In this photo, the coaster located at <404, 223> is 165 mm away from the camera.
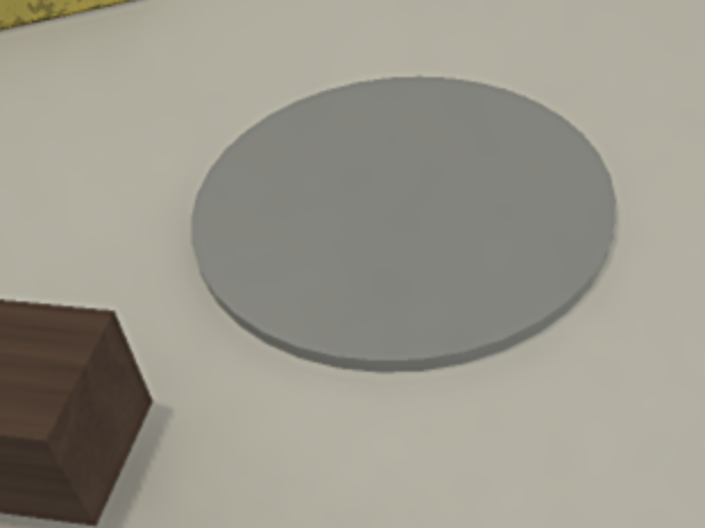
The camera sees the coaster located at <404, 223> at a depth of 165 mm.
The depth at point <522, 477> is 130 mm.
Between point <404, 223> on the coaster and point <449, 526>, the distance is 58 mm.
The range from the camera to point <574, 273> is 152 mm.
